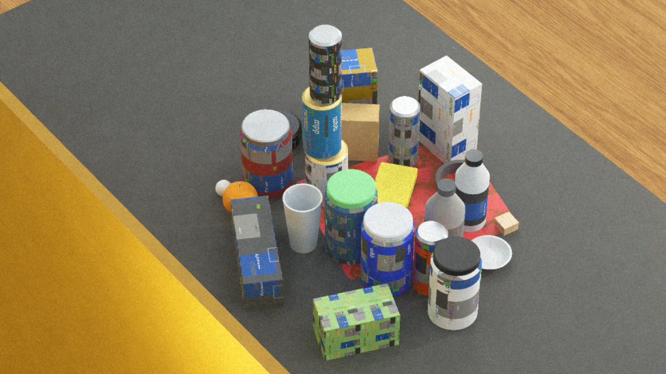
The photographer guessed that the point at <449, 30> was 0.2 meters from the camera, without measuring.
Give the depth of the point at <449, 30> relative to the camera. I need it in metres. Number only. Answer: 4.66
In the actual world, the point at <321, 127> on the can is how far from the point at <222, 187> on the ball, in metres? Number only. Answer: 0.24
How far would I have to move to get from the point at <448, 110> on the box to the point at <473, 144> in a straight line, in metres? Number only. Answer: 0.12
